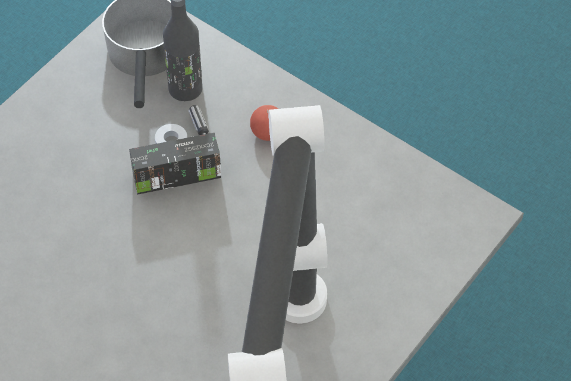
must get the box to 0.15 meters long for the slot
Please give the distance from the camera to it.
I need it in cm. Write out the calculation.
Actual size: about 18.3 cm
Opposite edges: (133, 171), (220, 154)
Size in pixels = sqrt((220 - 133)^2 + (171 - 154)^2) = 89 px
Focal length: about 1410 px
Distance from the camera = focal length * actual size / size in pixels = 1410 * 18.3 / 89 = 289.9 cm
